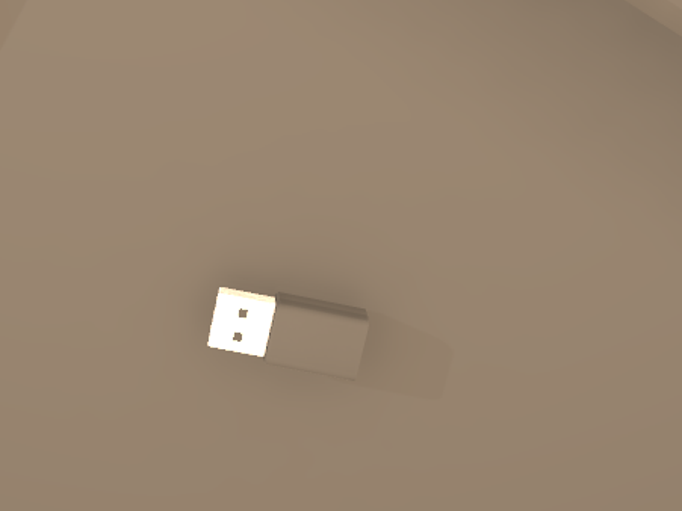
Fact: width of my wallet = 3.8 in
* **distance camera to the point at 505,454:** 9.7 in.
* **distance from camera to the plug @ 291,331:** 8.8 in.
